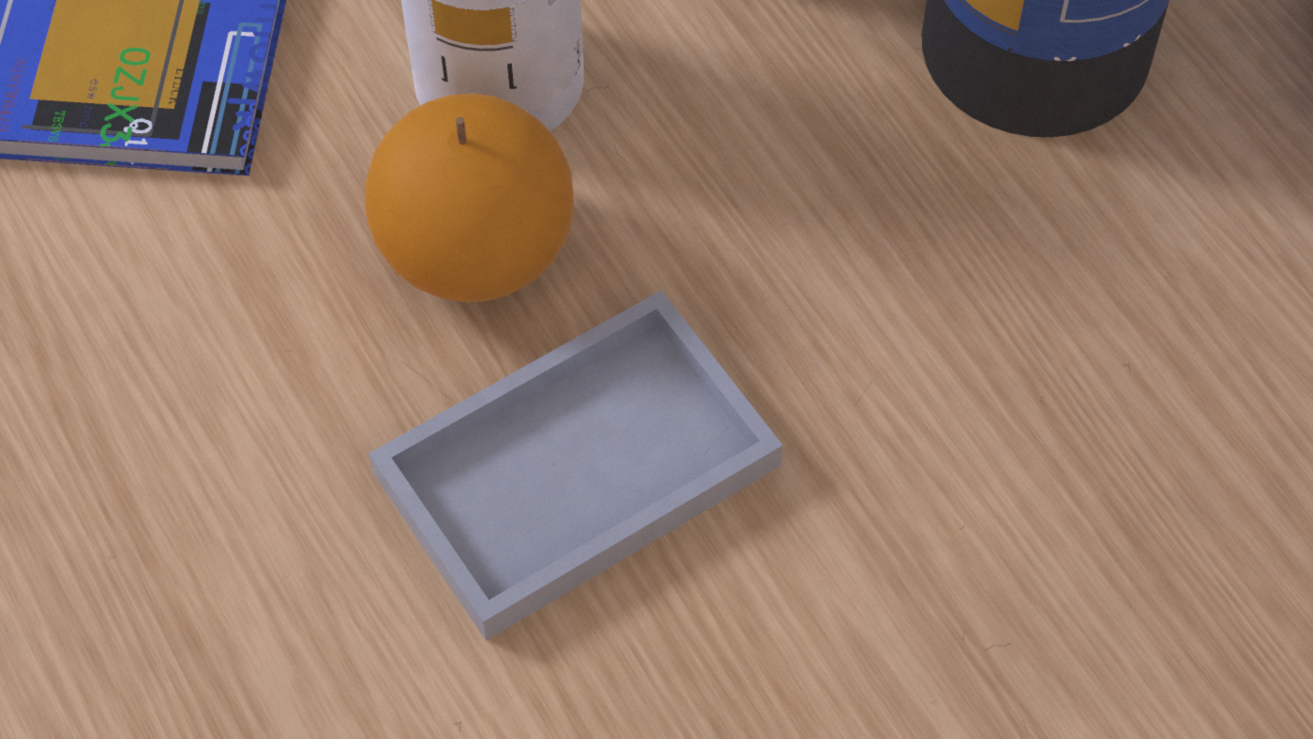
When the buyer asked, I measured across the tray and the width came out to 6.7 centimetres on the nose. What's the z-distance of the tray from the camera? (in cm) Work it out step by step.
Actual size = 6.7 cm (from the question)
Opposite edges: (523, 367), (633, 552)
Size in the image = √((633 - 523)² + (552 - 367)²) = 215 px
Focal length ≈ 2380 px
Distance = focal length × actual size / size in the image = 2380 × 6.7 / 215 = 74.2 cm
